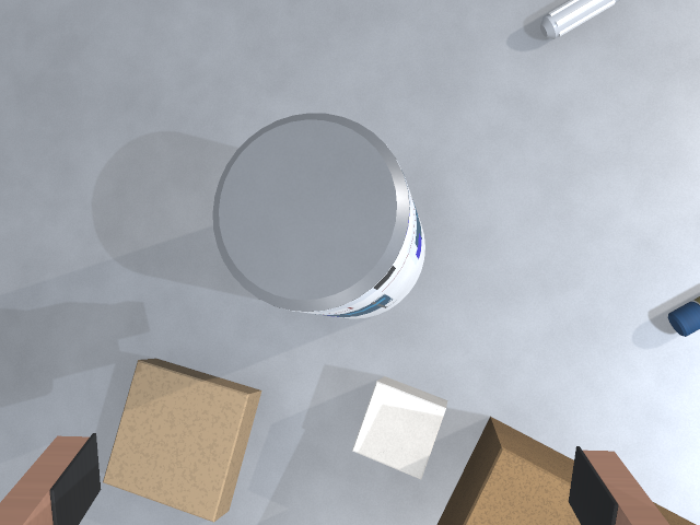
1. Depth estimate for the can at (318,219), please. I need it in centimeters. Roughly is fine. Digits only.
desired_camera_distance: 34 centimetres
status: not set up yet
22
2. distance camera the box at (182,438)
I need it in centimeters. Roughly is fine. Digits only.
31
